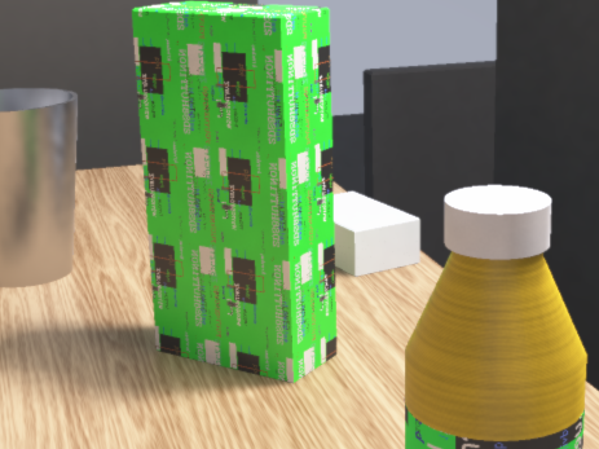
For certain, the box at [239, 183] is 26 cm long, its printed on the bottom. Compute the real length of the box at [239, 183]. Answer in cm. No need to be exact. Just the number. 26
